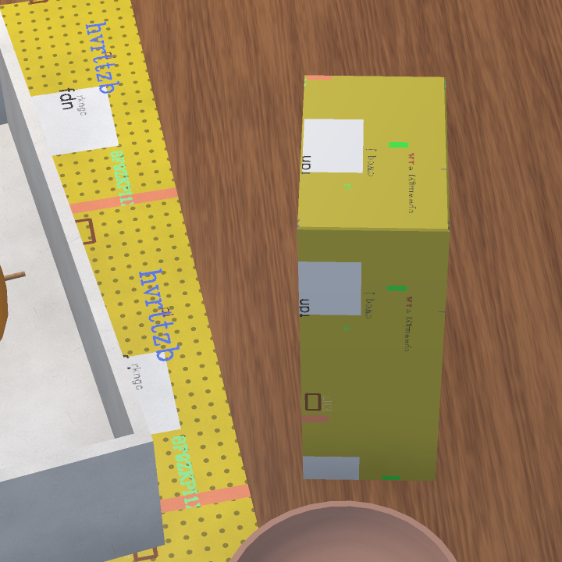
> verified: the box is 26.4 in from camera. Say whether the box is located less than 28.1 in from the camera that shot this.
Yep.
